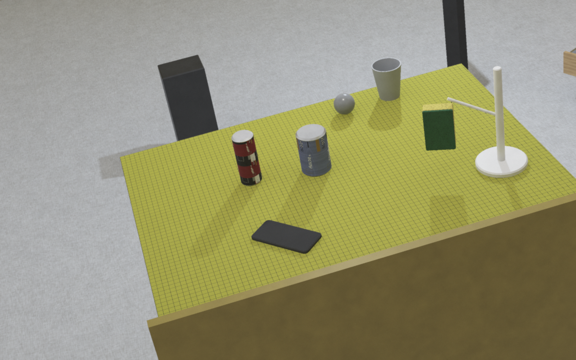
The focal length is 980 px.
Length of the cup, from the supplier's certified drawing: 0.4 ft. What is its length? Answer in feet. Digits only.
0.4

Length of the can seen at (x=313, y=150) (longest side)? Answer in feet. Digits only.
0.4

